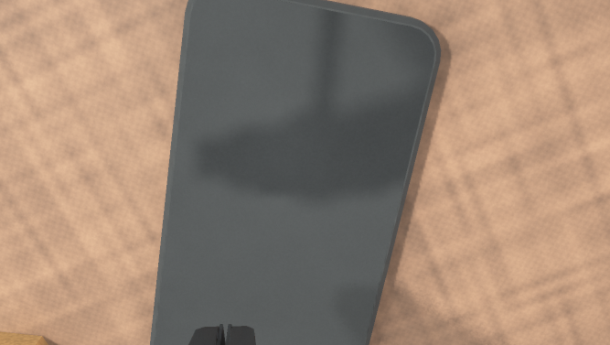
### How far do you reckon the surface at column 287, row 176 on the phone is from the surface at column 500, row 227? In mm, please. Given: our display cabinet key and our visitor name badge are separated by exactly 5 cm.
approx. 68 millimeters

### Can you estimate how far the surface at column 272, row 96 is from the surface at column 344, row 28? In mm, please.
approx. 27 millimeters

